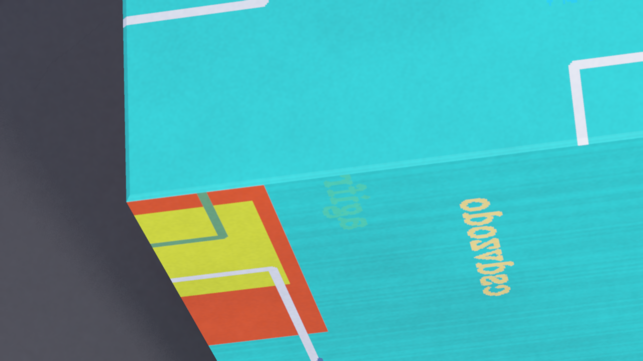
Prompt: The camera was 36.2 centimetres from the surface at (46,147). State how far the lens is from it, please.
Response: 36.2 centimetres

